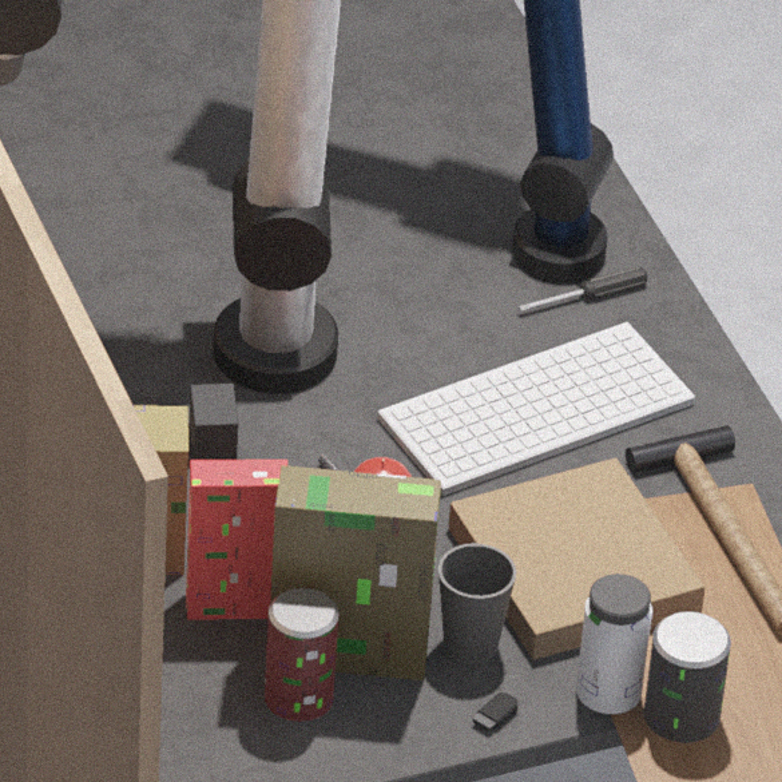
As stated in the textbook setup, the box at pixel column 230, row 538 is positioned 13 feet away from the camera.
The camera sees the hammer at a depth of 13.5 feet.
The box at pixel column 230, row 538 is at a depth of 13 feet.
